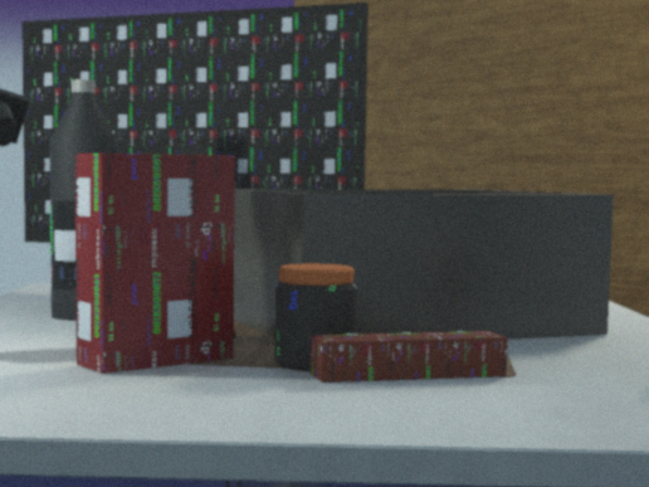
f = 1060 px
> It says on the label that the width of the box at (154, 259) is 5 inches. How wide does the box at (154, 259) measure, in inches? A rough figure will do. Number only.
5
